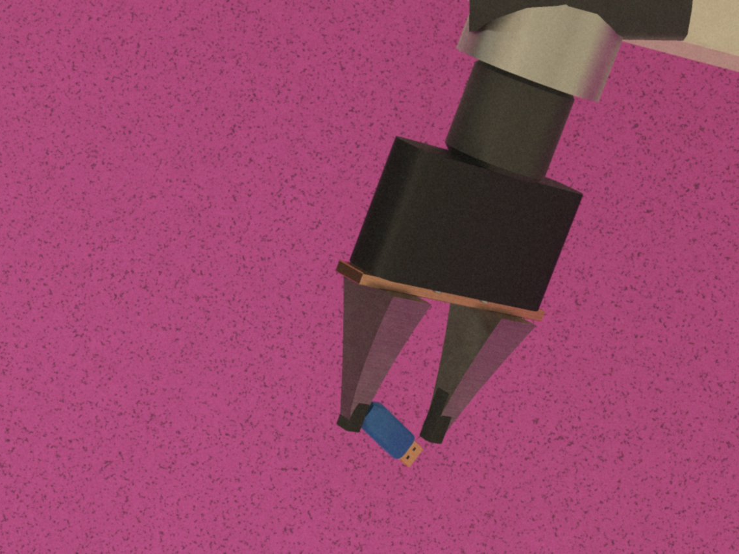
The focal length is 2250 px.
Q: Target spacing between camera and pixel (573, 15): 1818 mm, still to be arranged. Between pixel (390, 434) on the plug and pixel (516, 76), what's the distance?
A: 189 mm
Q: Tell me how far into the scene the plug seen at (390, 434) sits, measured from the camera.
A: 1117 mm
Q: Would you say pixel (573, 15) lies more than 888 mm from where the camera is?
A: yes
